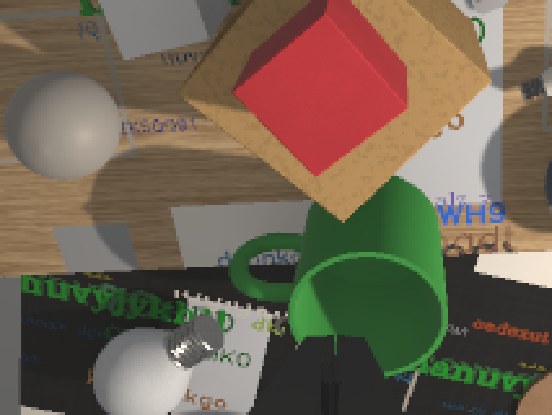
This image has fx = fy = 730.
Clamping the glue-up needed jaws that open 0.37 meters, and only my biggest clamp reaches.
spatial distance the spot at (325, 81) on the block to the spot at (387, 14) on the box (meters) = 0.05
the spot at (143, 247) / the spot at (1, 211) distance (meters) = 0.09
